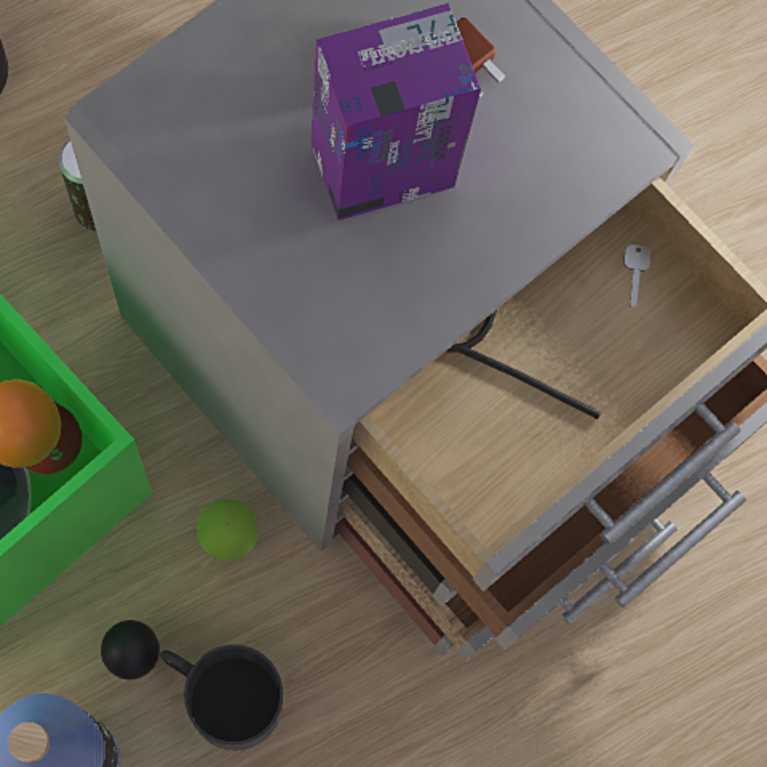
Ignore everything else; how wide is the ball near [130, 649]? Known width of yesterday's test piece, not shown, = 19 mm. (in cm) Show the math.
Distance ≈ 152.1 cm
Endpoints: (101, 649), (158, 649)
Size in the image = 158 − 101 = 57 px
Focal length ≈ 1600 px
Real size = distance × size in the image ÷ focal length = 152.1 × 57 ÷ 1600 = 5.4 cm
